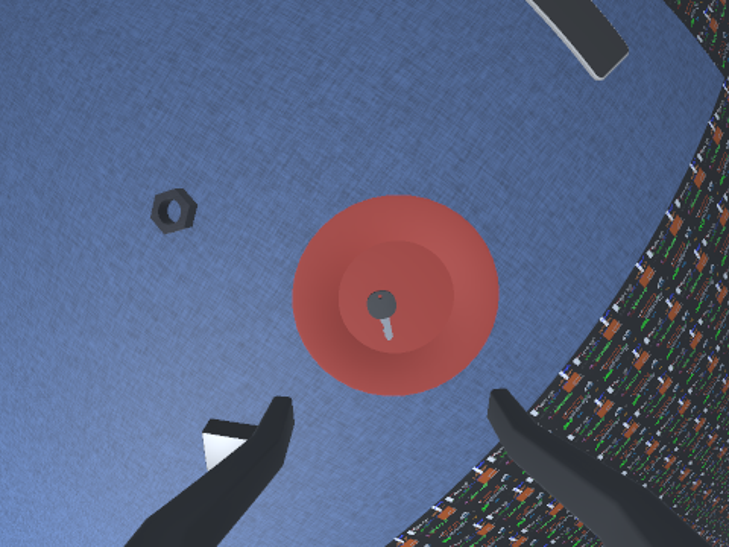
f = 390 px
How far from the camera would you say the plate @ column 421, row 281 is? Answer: 0.362 meters
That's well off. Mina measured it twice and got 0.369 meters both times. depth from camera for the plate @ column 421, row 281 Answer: 0.369 meters
